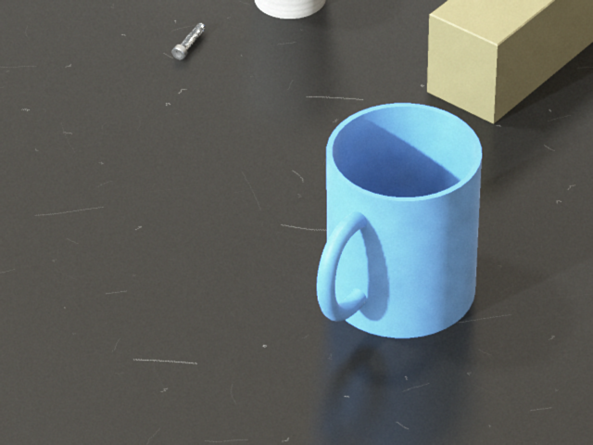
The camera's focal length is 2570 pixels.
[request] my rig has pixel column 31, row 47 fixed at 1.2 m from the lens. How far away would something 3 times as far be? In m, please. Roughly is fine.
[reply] 3.6 m.
